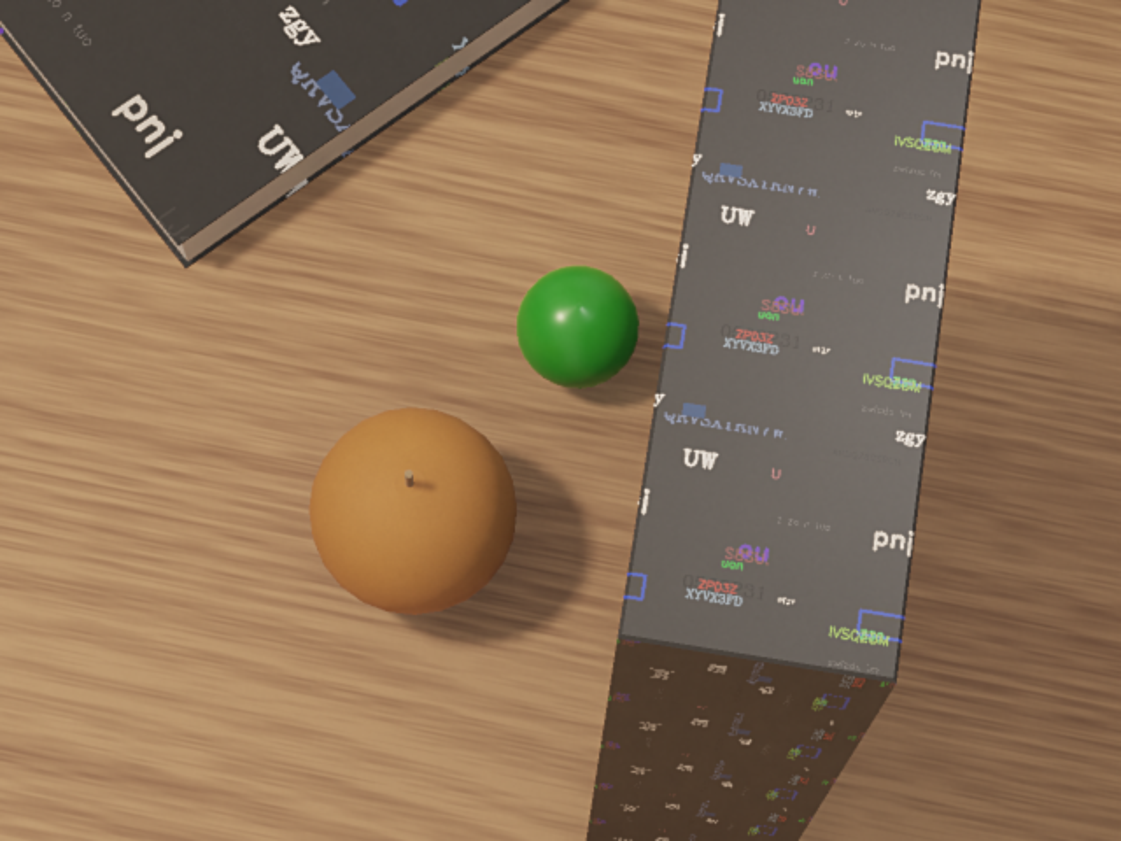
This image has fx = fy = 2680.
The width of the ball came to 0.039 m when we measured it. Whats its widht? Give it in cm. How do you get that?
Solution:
True size = 3.9 cm (as stated)
Answer: 3.9 cm
